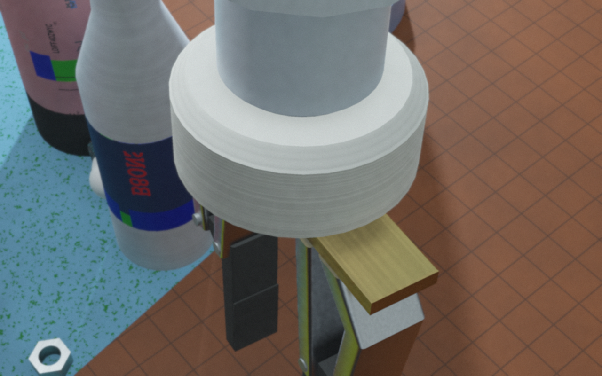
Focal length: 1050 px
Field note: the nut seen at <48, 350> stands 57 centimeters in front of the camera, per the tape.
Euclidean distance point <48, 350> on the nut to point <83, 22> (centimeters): 17.9
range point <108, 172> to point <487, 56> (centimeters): 29.1
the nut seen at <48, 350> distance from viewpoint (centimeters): 57
